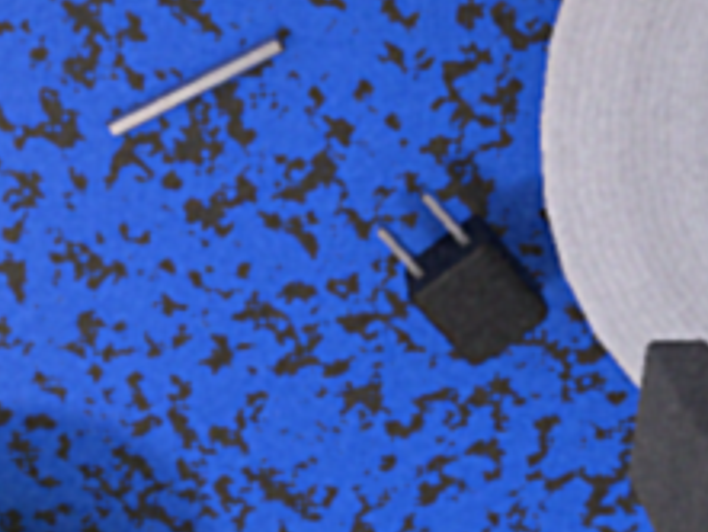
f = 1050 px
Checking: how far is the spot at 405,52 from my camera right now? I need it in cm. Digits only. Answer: 22.7
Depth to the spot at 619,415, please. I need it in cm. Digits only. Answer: 27.1
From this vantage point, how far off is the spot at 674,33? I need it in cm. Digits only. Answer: 21.6
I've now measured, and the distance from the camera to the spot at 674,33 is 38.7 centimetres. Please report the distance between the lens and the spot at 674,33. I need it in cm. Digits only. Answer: 38.7
